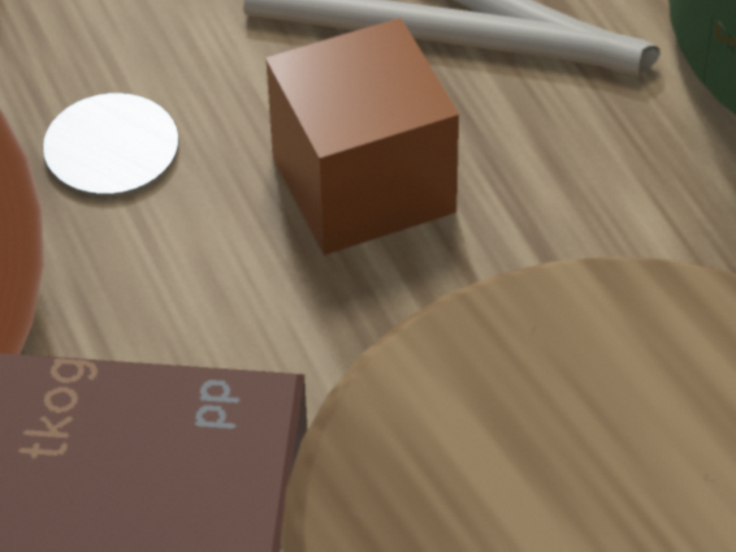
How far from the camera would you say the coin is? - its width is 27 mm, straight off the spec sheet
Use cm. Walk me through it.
True size = 2.7 cm (your figure)
Edge pixels: (43, 146), (177, 146)
Apparent size = 177 - 43 = 134 px
Focal length ≈ 2280 px
Distance = focal length · true size / apparent size = 2280 · 2.7 / 134 = 45.9 cm
